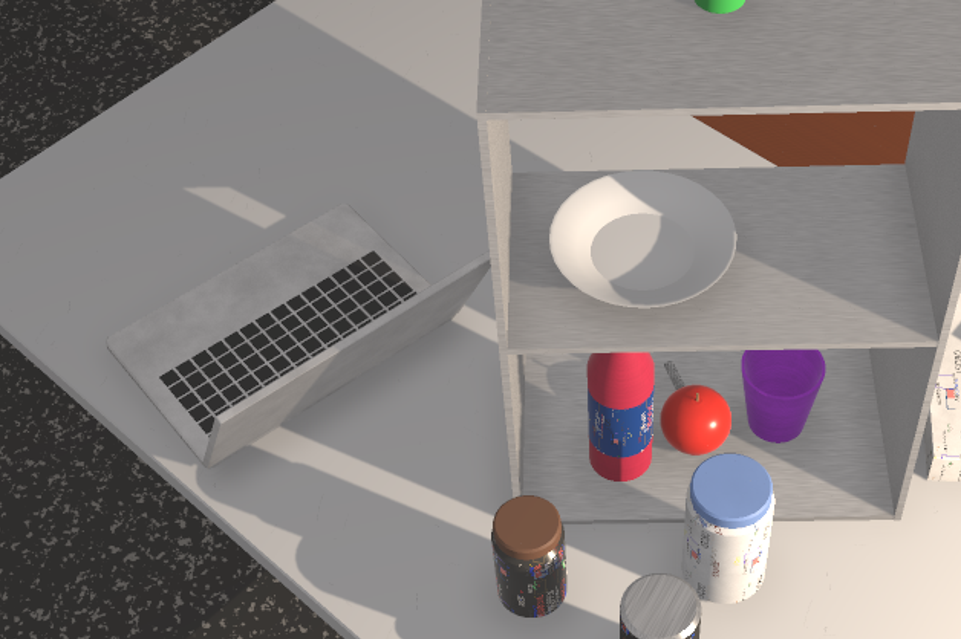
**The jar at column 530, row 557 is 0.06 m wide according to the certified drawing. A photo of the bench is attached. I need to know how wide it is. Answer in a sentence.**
It's 0.06 m.

